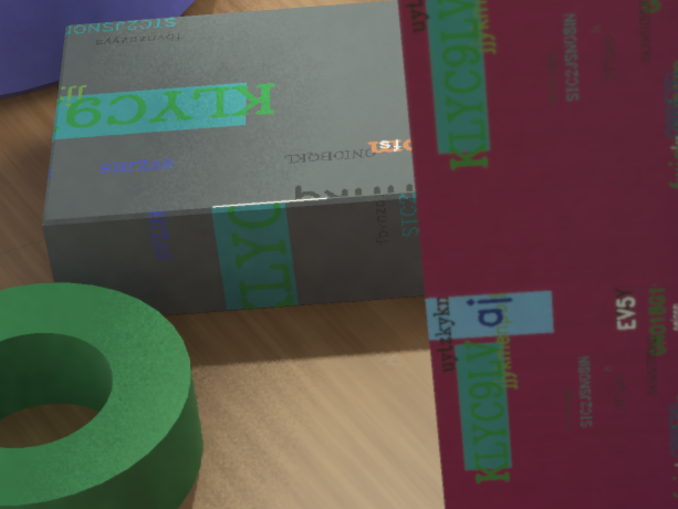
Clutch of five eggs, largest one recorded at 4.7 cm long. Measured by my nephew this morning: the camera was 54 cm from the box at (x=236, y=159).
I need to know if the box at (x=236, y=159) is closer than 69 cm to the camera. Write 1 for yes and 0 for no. 1
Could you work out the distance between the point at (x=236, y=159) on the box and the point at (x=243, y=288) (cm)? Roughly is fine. About 3 cm.
